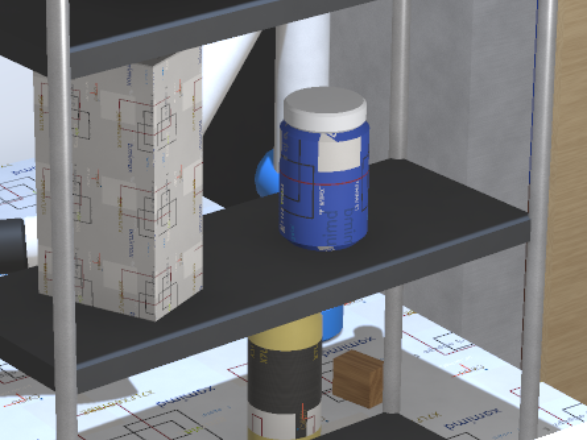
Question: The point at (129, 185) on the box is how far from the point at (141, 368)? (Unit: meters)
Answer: 0.12 metres.

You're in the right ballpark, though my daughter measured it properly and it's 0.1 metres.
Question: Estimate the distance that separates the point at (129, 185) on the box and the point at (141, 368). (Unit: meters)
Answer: 0.1 metres.

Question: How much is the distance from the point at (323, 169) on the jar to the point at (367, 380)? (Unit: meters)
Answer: 0.3 metres.

